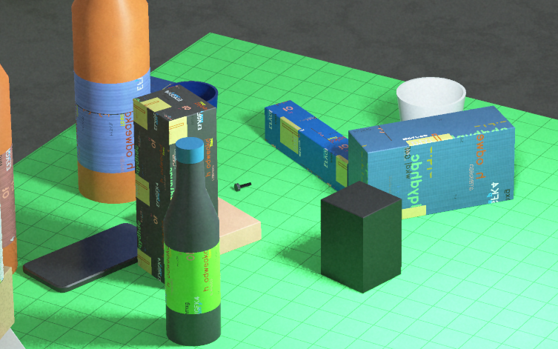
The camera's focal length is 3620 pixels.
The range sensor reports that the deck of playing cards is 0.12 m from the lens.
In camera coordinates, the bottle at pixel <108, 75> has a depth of 4.14 m.
